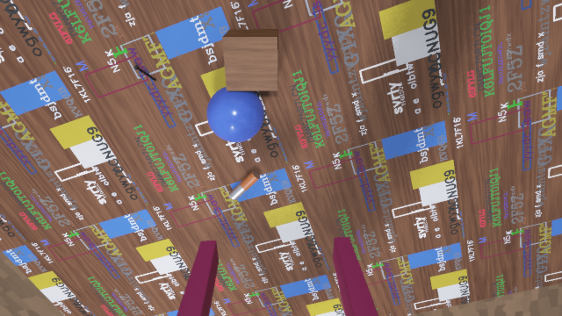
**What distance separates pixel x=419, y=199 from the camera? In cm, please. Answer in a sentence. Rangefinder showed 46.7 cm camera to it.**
Along the camera's viewing axis, pixel x=419, y=199 is 46.7 cm out.

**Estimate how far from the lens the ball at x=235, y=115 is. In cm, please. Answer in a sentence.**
The depth at the ball at x=235, y=115 is 34.5 cm.

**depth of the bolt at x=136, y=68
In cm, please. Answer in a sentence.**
The bolt at x=136, y=68 sits 37.8 cm from the camera.

